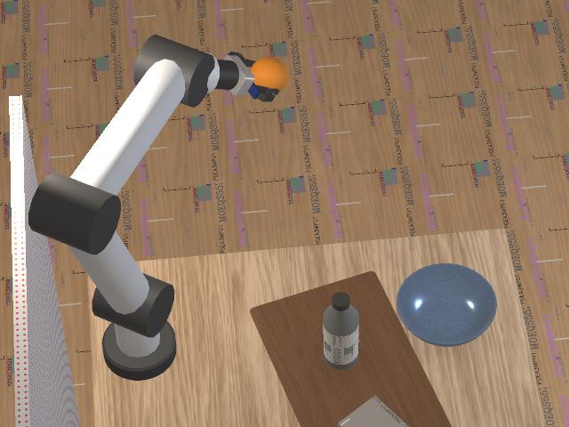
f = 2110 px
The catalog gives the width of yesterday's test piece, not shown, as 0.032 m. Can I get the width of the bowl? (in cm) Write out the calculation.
Distance from the camera ≈ 360.8 cm
Endpoints: (396, 305), (496, 305)
Span in the image = 496 - 396 = 100 px
Physical span = distance from the camera × span in the image / focal length = 360.8 × 100 / 2110 = 17.1 cm
